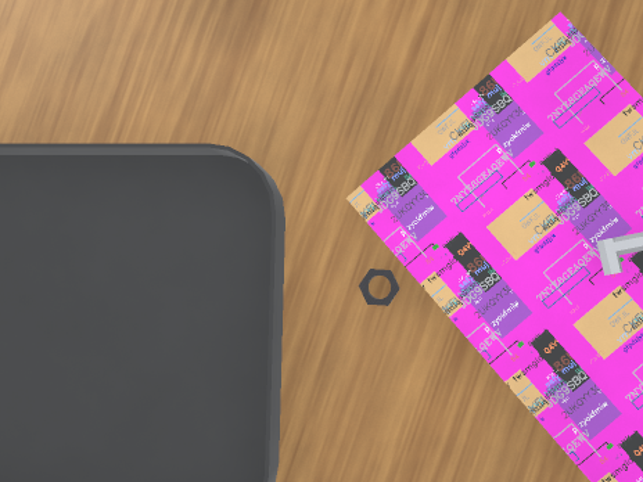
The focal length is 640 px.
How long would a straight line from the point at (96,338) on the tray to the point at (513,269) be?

Around 0.236 meters.

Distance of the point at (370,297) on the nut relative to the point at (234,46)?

Straight line: 0.166 meters.

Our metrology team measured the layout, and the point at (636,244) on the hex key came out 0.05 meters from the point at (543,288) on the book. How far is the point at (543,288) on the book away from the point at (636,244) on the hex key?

That's given as 0.05 meters.

